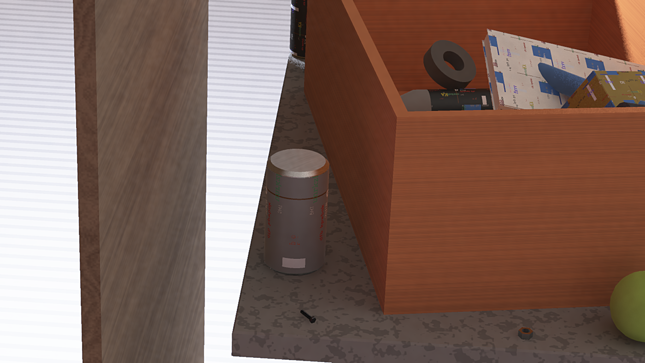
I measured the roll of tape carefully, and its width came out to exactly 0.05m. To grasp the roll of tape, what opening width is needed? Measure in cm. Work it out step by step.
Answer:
Physical size ~ 5.0 cm (your figure)
So the width is 5.0 cm.
